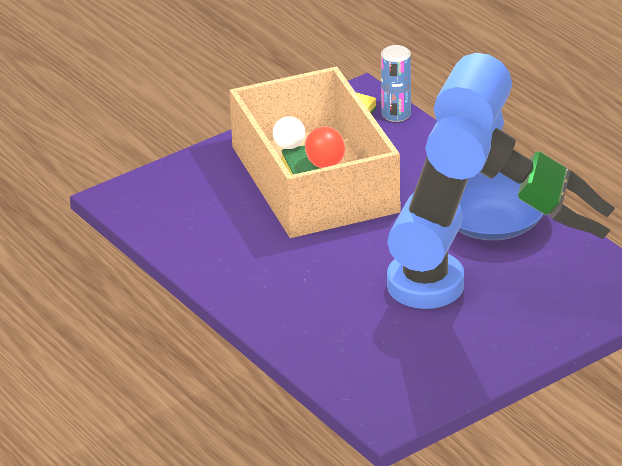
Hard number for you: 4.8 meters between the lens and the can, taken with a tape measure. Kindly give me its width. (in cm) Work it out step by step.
Distance from the camera = 480.0 cm (given)
Edge pixels: (381, 83), (410, 83)
Apparent size = 410 - 381 = 29 px
Focal length ≈ 2710 px
Actual size = distance from the camera · apparent size / focal length = 480.0 · 29 / 2710 = 5.1 cm
